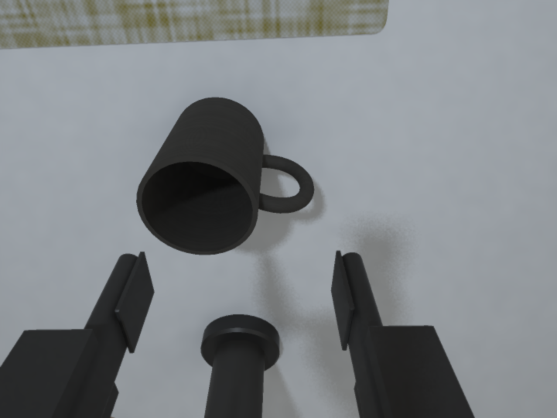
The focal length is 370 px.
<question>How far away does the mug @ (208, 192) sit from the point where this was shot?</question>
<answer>I'd estimate 28.5 cm.</answer>
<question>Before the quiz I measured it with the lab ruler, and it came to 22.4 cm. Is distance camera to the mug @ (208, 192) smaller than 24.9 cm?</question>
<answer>Yep.</answer>
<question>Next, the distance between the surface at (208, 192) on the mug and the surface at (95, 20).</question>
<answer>I get 10.6 cm.</answer>
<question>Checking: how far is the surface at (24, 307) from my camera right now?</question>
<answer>31.8 cm from the camera.</answer>
